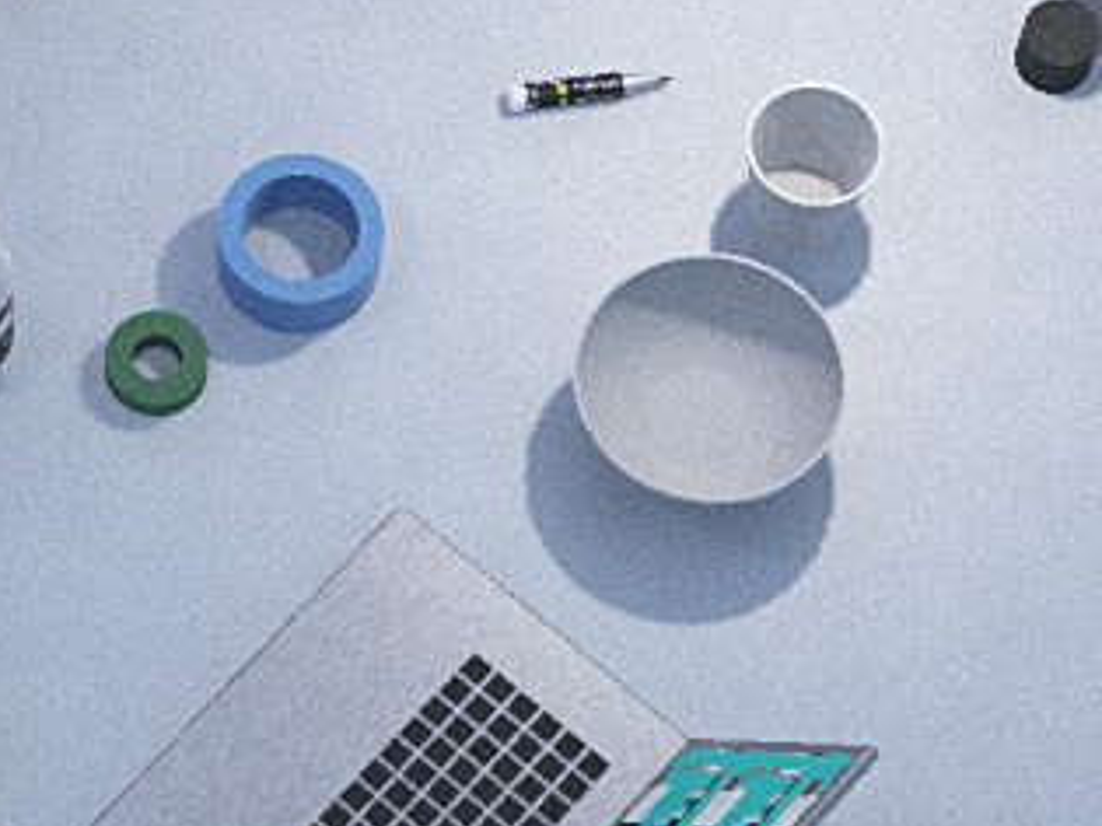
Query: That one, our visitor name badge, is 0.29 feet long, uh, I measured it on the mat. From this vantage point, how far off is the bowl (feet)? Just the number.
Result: 12.1
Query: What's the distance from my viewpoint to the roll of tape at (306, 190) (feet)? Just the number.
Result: 12.2
